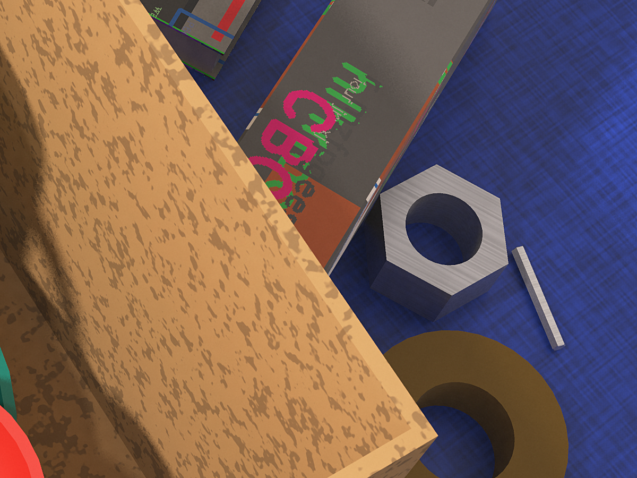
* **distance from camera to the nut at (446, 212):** 0.62m
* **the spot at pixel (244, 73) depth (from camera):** 0.64m
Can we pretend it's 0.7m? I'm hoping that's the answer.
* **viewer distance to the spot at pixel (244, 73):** 0.64m
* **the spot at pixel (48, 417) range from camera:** 0.57m
